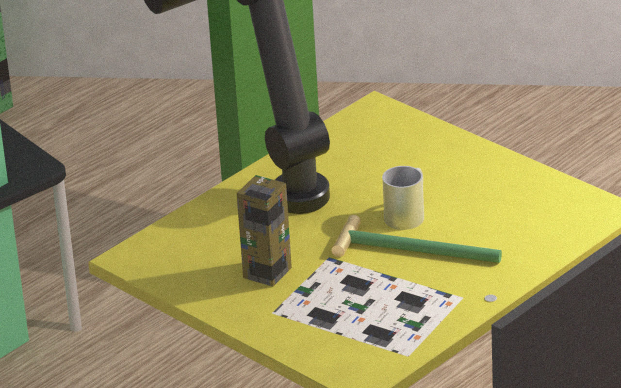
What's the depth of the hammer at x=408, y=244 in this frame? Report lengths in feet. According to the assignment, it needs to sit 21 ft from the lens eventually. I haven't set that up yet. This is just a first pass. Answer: 17.3
